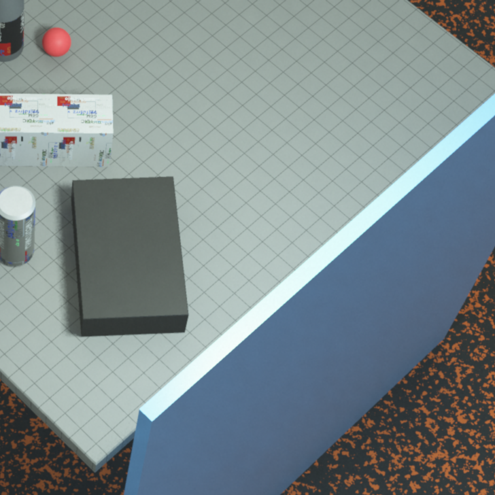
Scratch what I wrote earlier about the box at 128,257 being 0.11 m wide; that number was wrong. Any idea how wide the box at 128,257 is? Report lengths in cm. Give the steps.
Depth ≈ 213.4 cm
Edges: (75, 260), (181, 252)
Apparent span = √((181 − 75)² + (260 − 252)²) = 106 px
Focal length ≈ 1590 px
Actual span = depth × apparent span / focal length = 213.4 × 106 / 1590 = 14.2 cm
